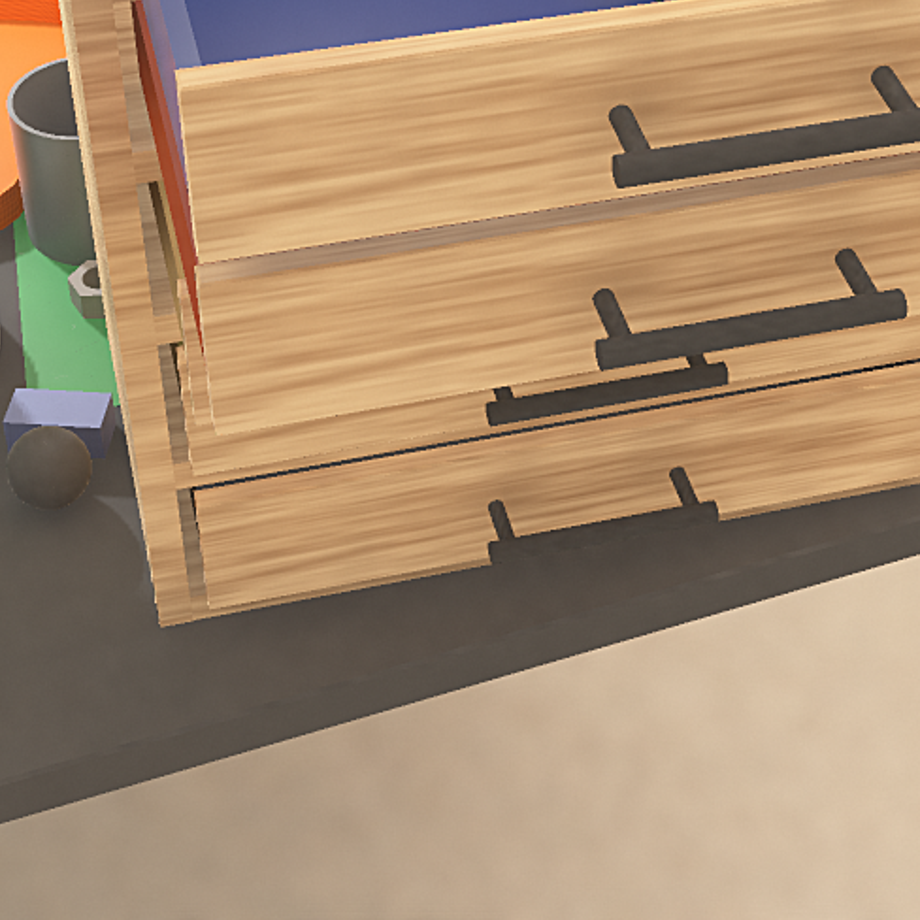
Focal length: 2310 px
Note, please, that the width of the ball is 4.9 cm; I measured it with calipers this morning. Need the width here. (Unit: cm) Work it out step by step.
True span: about 4.9 cm (your figure)
No estimate is needed, so the answer is 4.9 cm.
